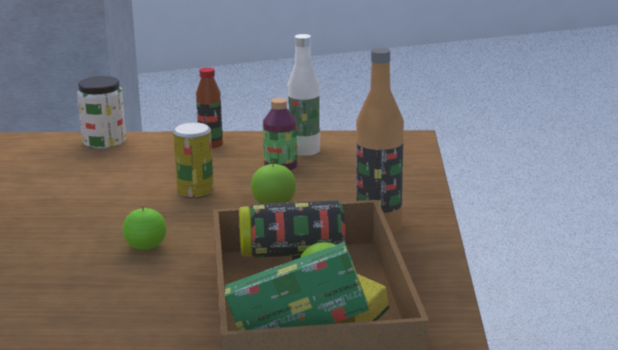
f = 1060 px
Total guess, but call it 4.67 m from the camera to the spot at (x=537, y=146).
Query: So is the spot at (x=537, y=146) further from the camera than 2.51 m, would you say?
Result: Yes
